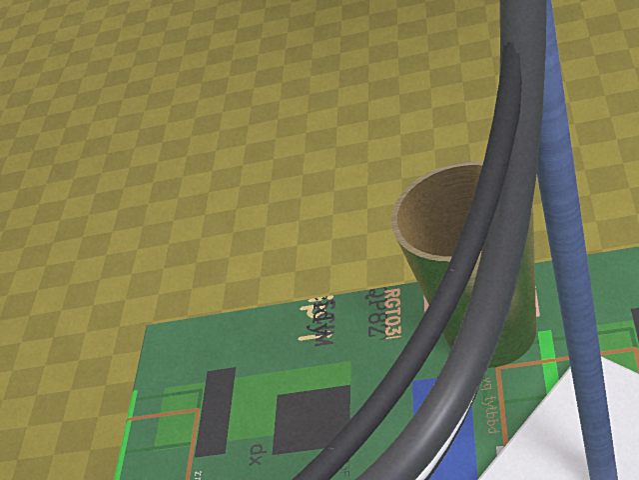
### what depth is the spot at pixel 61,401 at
~1558mm

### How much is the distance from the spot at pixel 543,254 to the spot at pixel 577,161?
~203mm

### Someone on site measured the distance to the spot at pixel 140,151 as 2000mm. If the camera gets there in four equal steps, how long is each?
500mm

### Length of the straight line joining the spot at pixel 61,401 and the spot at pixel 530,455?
~1216mm

